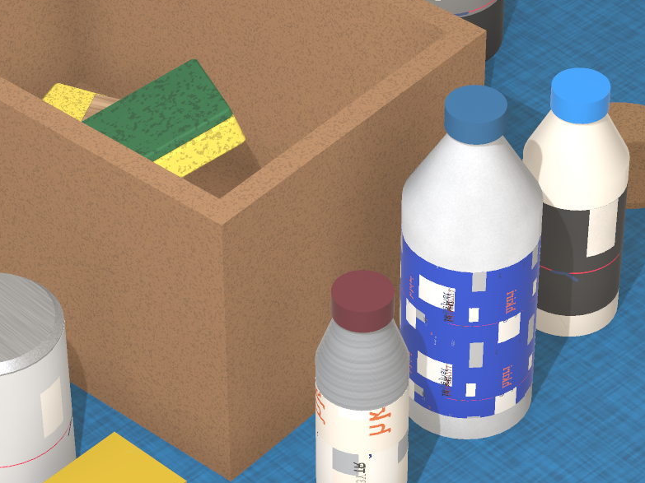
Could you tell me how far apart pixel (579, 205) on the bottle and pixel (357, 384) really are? 0.18 m.
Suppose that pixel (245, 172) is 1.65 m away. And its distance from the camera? 1.65 m.
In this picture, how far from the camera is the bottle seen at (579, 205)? 1.49 m.
